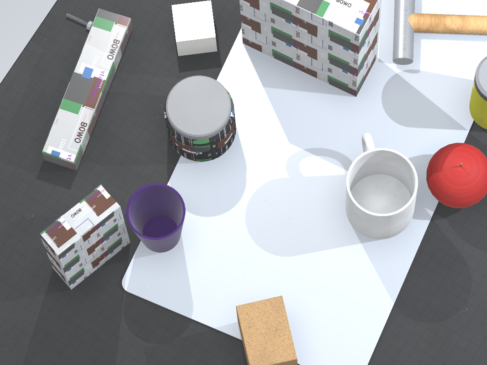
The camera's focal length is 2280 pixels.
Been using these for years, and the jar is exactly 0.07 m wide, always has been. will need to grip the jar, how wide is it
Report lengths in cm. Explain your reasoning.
Physical size = 7.0 cm, as given
No estimate is needed, so the answer is 7.0 cm.
